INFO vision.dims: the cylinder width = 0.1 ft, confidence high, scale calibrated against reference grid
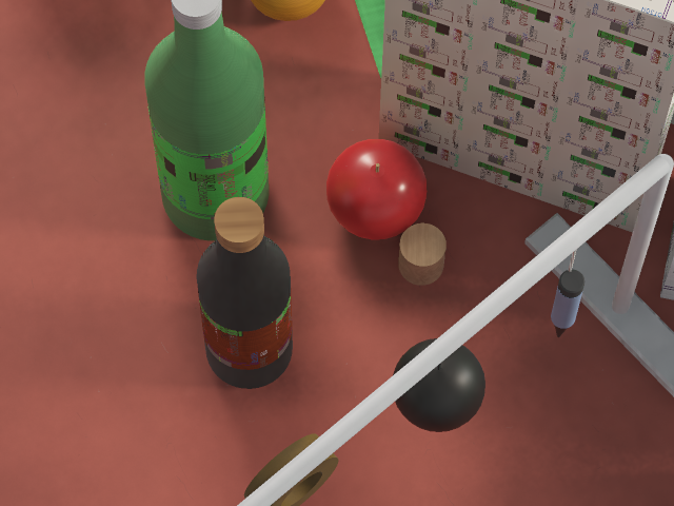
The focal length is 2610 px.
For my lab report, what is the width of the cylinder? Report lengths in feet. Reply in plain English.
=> The physical width of the cylinder comes out to 0.1 ft.
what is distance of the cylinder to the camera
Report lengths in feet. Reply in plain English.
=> The camera sees the cylinder at a depth of 5.6 ft.
